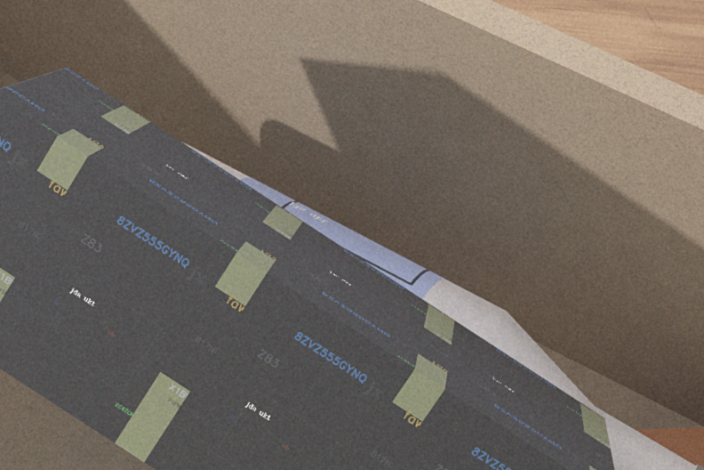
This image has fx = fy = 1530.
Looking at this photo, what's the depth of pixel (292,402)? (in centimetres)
Approx. 40.4 cm

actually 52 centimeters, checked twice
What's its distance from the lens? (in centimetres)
52 cm

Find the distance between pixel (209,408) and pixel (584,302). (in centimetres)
Approx. 23.7 cm

